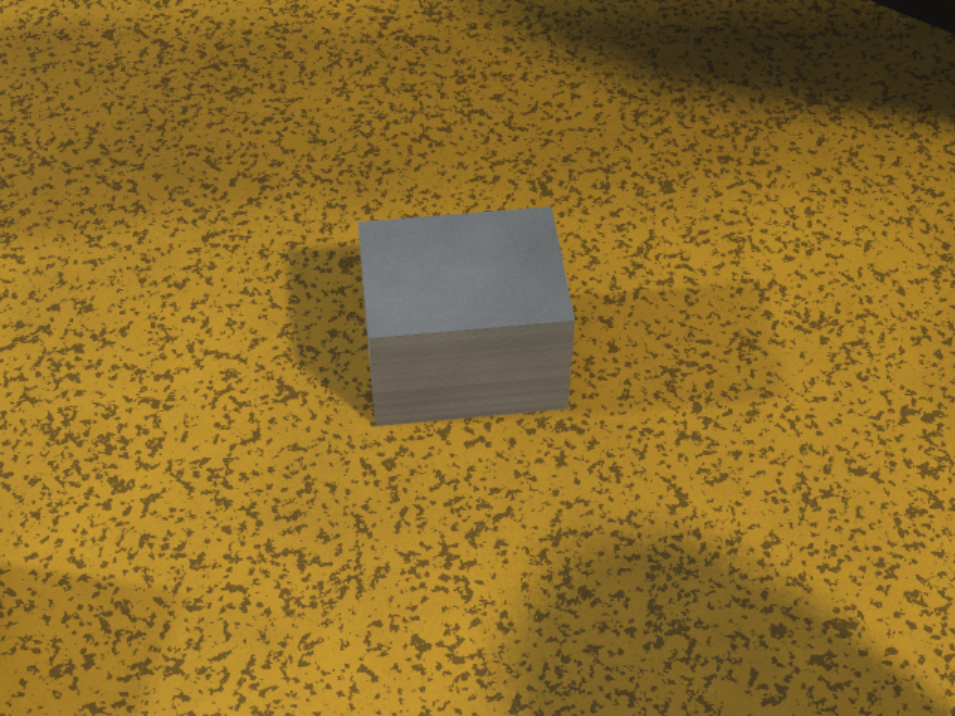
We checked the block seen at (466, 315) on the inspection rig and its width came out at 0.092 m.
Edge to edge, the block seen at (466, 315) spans 0.092 m.
